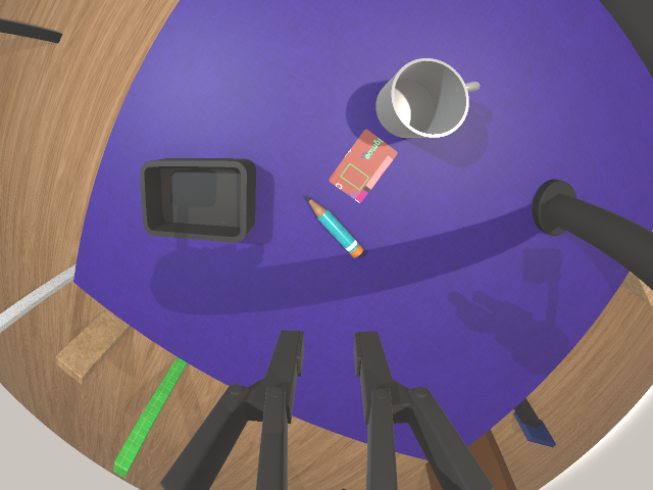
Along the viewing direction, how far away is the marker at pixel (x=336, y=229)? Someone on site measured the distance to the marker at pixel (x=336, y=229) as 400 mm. 400 mm.
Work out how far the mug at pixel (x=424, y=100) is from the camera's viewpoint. Approx. 354 mm.
